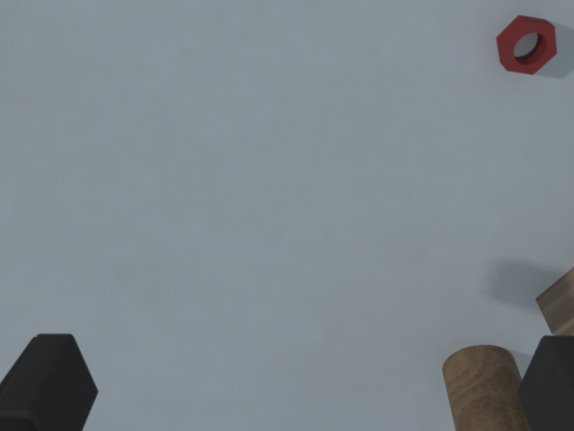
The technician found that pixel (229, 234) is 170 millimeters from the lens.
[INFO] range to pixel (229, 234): 170 millimeters
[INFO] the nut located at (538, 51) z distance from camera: 118 millimeters
